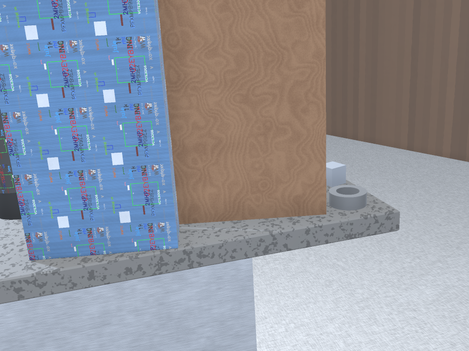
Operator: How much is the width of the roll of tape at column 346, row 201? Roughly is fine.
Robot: 5cm.
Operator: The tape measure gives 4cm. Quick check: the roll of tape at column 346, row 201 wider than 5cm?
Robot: No.
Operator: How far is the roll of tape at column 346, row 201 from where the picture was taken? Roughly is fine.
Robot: 56cm.
